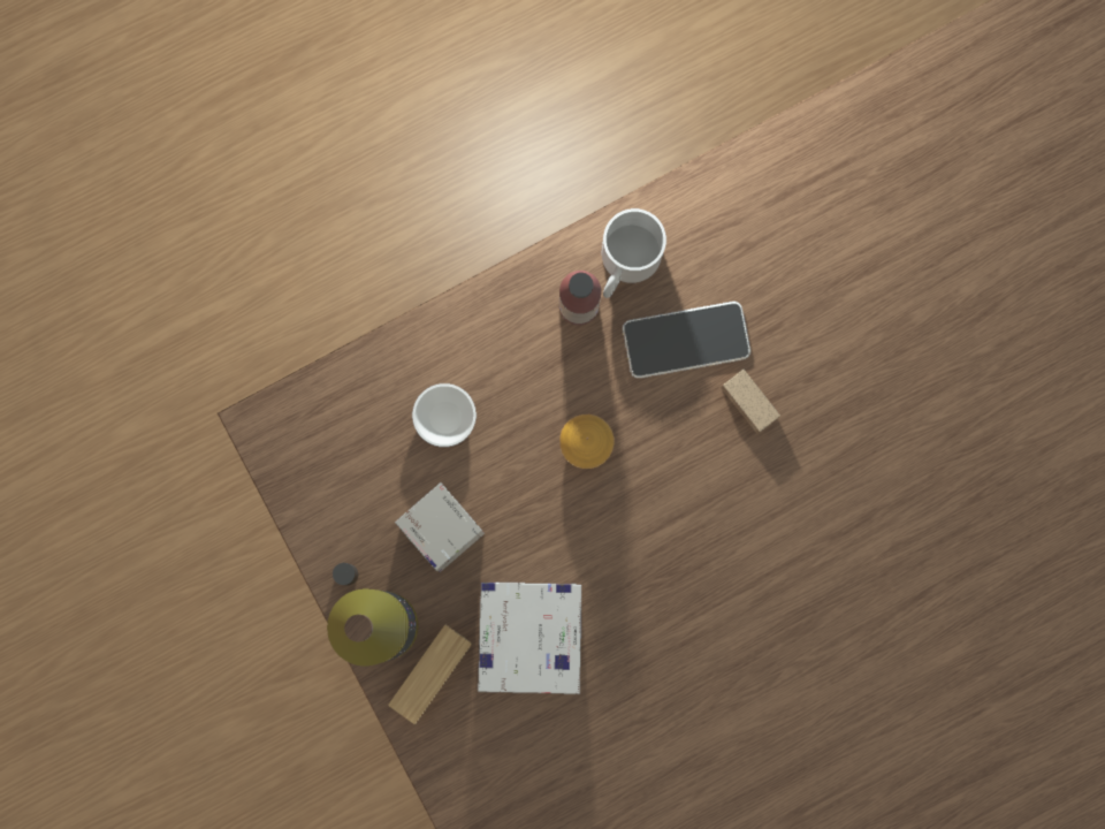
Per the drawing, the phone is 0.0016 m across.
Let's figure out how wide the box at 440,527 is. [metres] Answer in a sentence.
It's about 0.07 m across.
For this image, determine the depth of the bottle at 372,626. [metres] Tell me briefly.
Looks like 1.95 m.
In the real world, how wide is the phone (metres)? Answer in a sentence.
I think there's been a mix-up: it looks like 0.08 m, not 0.0016 m.
